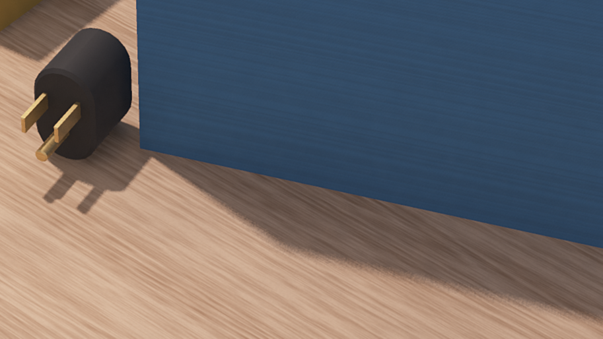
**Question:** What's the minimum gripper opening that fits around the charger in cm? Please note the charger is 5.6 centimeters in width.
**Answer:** 5.6

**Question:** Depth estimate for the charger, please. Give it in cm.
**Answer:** 104.7

